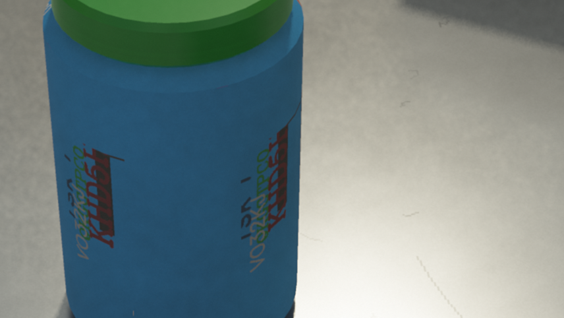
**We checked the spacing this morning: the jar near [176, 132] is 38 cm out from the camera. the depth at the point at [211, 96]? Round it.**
38 cm.

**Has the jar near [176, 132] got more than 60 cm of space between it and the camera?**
No.

